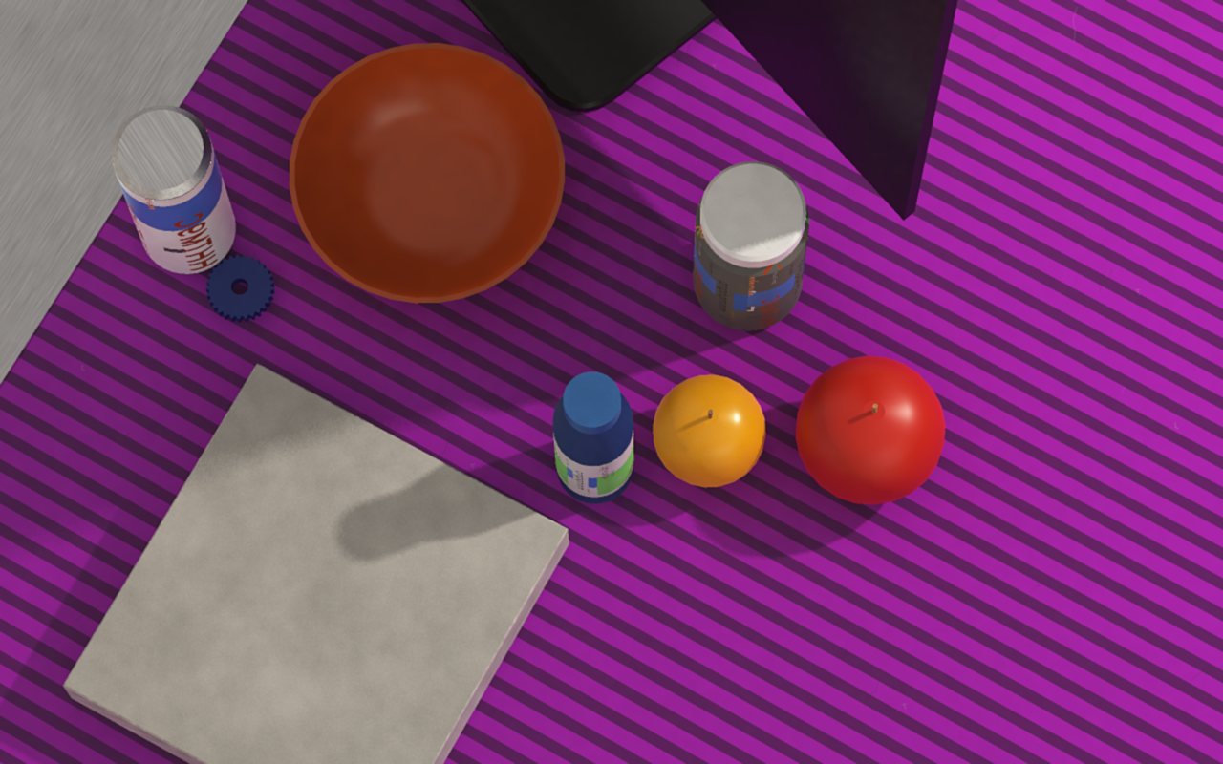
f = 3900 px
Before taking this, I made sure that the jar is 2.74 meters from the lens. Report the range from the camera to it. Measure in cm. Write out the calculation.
Depth ≈ 274.0 cm, as given
There's nothing to calculate: the depth is 274.0 cm.
